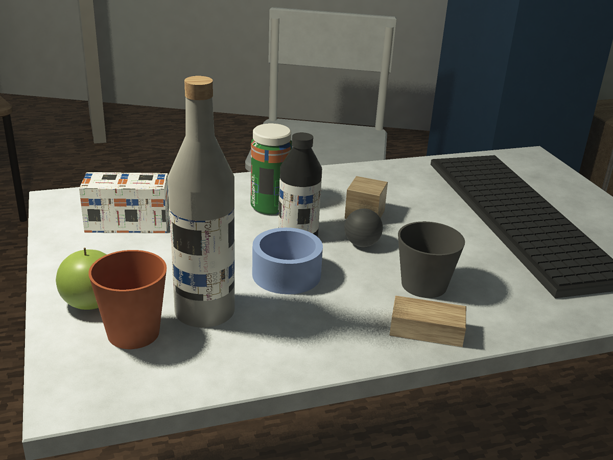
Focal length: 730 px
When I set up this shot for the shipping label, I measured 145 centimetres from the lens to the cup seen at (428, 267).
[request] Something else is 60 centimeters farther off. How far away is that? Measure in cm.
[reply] 205 centimeters
